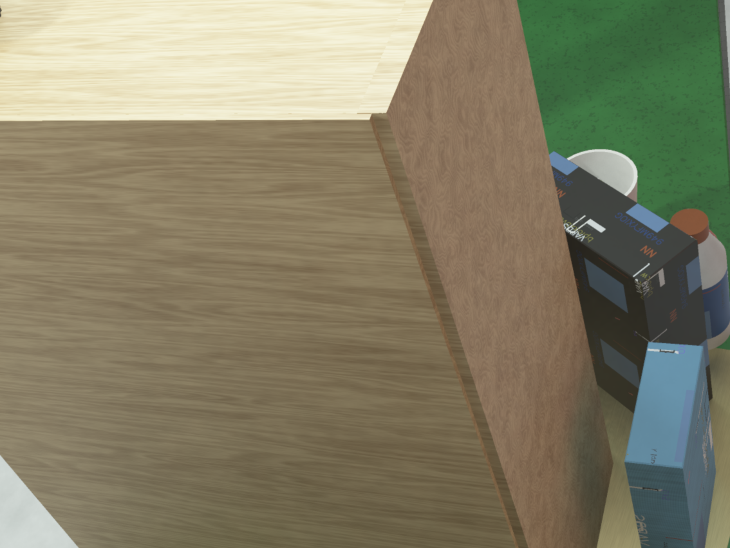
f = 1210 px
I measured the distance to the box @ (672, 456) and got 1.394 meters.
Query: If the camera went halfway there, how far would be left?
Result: 0.697 meters
